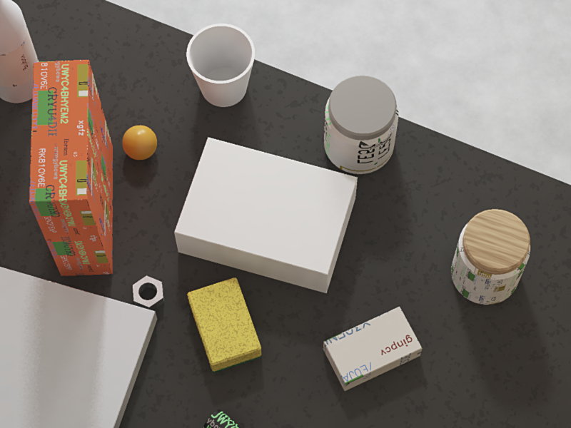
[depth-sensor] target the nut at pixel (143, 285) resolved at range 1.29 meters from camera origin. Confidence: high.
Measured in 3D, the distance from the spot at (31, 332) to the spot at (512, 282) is 0.43 meters.
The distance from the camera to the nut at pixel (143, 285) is 1.29 meters.
